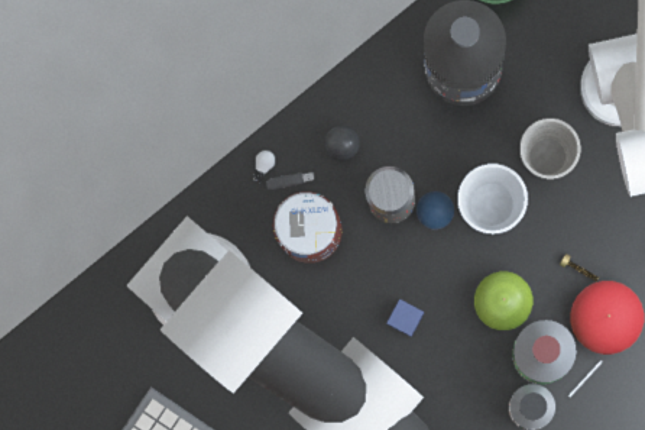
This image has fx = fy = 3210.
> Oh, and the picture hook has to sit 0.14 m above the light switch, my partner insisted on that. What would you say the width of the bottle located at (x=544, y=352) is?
about 0.07 m
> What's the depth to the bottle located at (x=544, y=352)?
about 3.45 m
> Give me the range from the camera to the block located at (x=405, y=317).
about 3.59 m
